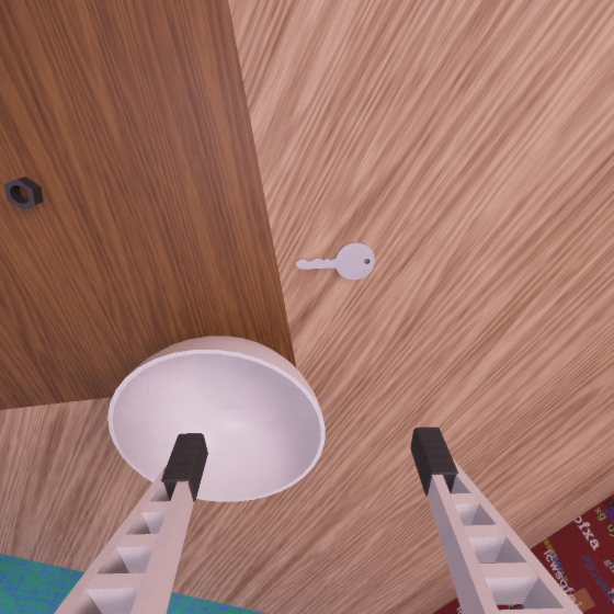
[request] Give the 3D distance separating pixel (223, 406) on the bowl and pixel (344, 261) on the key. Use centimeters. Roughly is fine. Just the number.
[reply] 16
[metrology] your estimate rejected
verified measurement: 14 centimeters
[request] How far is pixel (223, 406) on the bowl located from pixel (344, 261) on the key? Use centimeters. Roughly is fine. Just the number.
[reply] 14
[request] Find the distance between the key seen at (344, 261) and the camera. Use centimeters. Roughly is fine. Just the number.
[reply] 21
